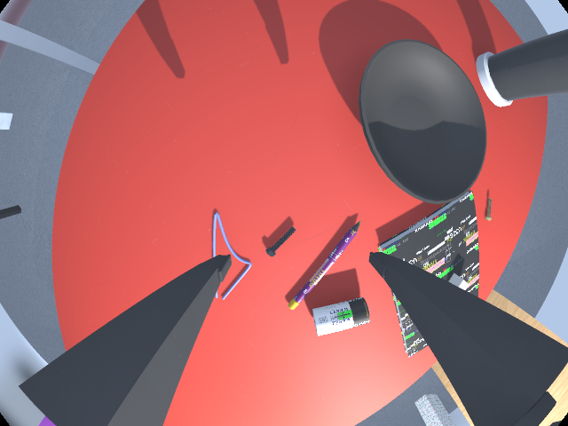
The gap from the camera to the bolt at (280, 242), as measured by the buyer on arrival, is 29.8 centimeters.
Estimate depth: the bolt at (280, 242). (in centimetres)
29.8 centimeters

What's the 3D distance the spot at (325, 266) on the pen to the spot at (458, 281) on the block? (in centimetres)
26.6 centimeters

